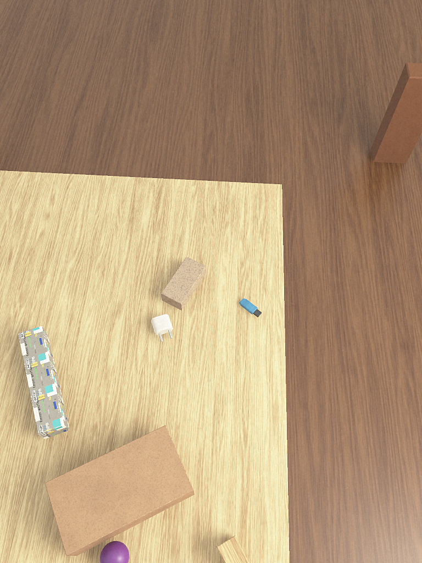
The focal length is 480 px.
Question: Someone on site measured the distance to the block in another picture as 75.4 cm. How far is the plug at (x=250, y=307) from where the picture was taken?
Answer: 95.4 cm

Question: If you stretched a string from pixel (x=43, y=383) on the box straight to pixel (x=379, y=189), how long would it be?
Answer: 161.6 cm

